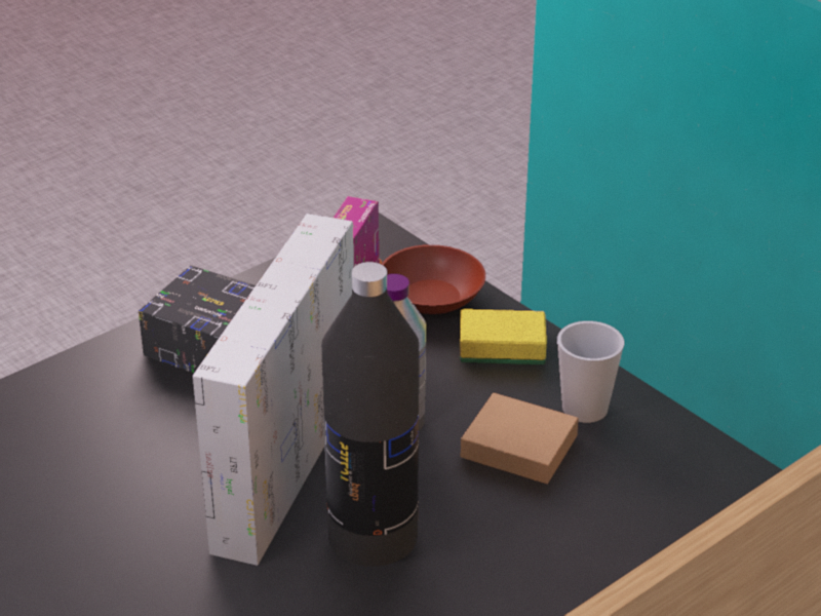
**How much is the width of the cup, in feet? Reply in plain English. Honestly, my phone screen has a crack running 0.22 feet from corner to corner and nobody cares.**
I'd put it at 0.2 feet.

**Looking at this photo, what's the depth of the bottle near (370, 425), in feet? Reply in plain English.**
Somewhere near 4.8 feet.

